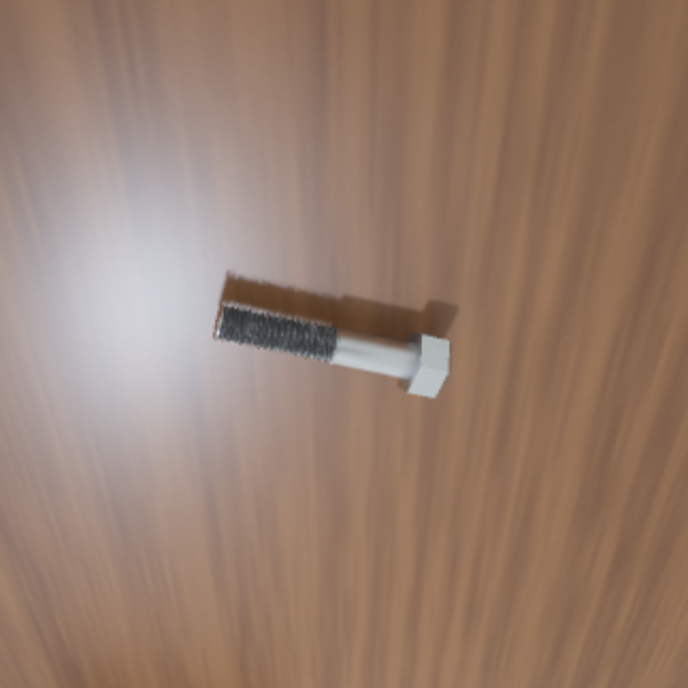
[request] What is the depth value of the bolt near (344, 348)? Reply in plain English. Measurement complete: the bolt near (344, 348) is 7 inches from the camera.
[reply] The bolt near (344, 348) is at a depth of 7 inches.
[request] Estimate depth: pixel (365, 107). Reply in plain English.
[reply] Seen from the camera, pixel (365, 107) lies at a depth of 6 inches.
